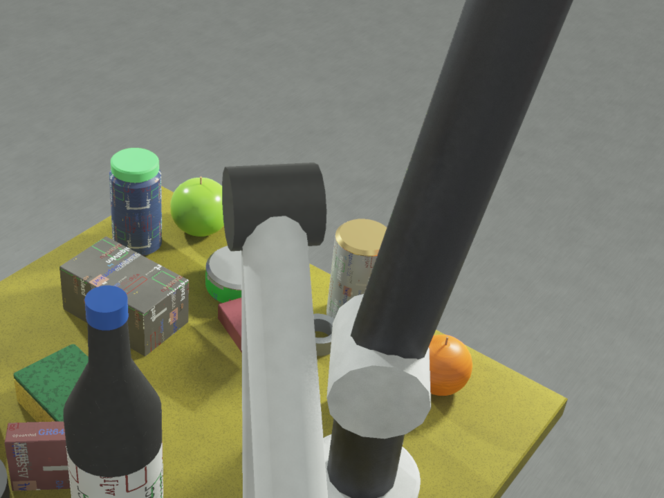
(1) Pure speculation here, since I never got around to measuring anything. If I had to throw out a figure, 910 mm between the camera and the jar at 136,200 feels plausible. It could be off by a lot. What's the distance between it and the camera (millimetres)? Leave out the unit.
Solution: 1183
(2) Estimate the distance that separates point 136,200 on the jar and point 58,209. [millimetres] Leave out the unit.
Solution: 1372
